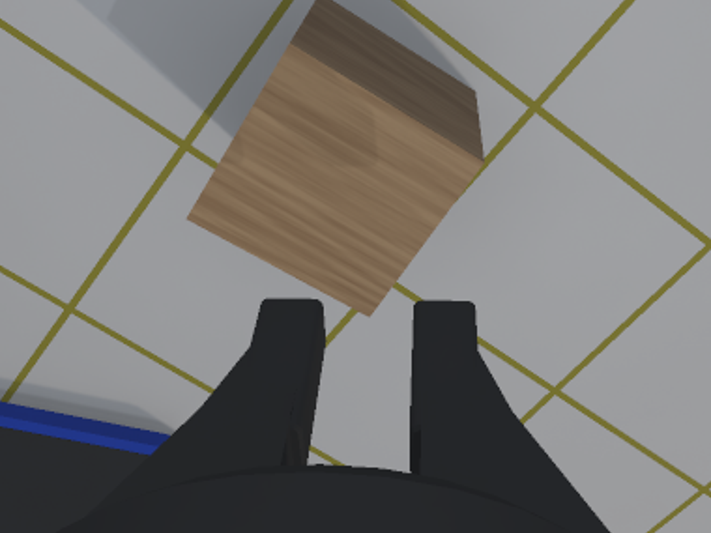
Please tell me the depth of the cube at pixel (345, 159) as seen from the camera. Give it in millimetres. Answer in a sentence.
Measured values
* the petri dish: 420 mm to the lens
It's roughly 146 mm from the lens.
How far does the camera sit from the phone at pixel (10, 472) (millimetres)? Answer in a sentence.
The camera is 235 mm from the phone at pixel (10, 472).
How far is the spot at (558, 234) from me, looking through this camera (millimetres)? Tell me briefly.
194 mm from the camera.
